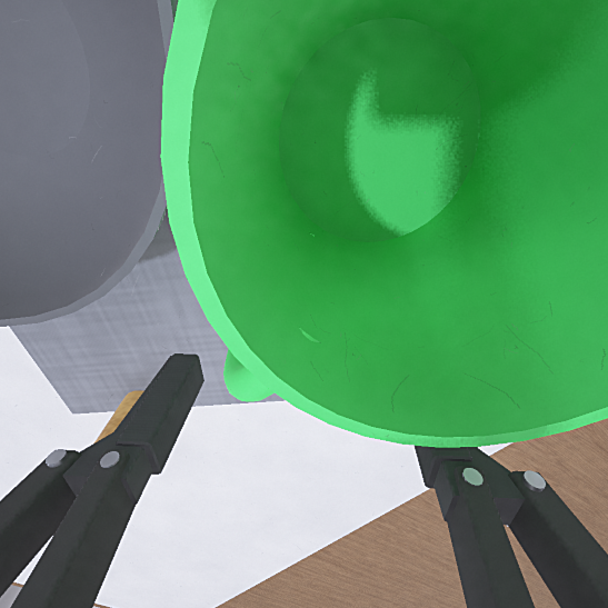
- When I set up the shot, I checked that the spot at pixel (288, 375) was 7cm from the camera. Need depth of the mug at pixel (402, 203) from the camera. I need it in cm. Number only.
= 17.6
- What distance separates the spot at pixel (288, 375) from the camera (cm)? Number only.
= 7
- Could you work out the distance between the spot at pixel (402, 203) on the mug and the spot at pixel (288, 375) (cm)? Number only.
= 14
